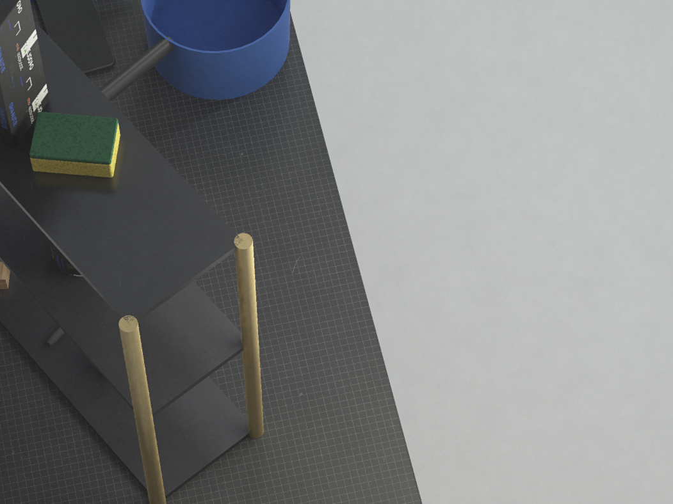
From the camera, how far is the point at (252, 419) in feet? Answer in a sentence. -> In camera coordinates, the point at (252, 419) has a depth of 9.1 feet.
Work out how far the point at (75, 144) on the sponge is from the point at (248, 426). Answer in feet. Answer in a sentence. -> Measured in 3D, the distance from the point at (75, 144) on the sponge to the point at (248, 426) is 1.7 feet.
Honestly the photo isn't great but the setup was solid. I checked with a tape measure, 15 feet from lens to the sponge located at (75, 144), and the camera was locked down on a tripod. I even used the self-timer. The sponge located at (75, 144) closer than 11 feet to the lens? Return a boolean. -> false
